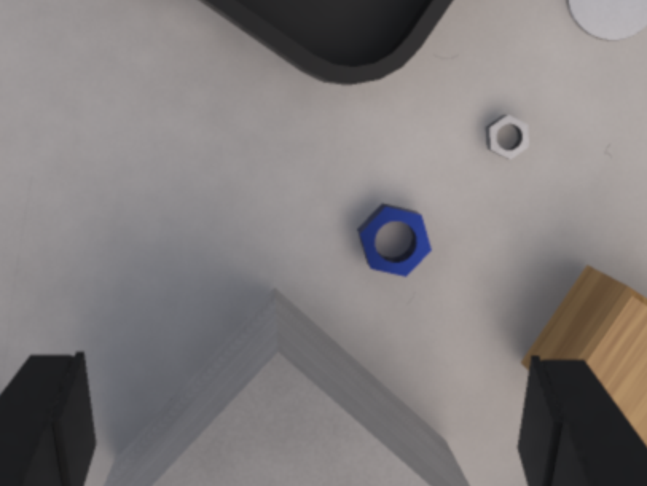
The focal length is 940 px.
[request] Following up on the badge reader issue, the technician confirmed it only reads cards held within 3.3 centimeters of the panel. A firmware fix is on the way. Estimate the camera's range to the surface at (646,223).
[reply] The depth is 24.6 centimeters.
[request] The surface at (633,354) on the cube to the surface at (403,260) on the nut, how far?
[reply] roughly 5.8 centimeters
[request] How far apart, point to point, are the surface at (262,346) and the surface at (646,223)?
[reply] About 11.1 centimeters apart.
